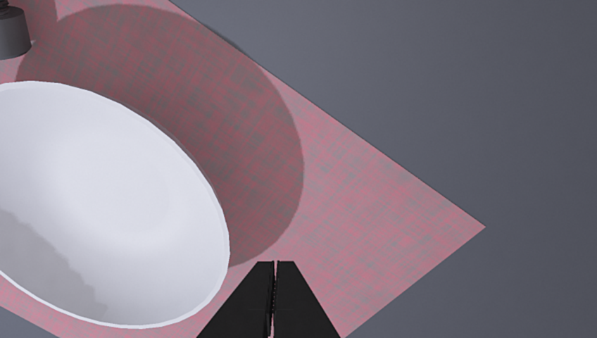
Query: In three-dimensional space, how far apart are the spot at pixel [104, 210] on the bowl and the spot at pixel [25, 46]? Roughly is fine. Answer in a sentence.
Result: I get 11 centimeters.
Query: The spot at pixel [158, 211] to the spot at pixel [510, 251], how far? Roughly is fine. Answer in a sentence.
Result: I get 22 centimeters.
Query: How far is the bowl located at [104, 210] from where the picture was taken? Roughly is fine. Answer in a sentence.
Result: It's 30 centimeters away.
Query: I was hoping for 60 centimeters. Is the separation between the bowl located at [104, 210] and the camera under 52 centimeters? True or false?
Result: True.
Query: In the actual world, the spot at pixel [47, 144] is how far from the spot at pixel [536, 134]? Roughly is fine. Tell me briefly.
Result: About 27 centimeters, straight-line.
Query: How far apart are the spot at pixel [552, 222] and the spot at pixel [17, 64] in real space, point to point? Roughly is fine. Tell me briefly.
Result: approx 31 centimeters
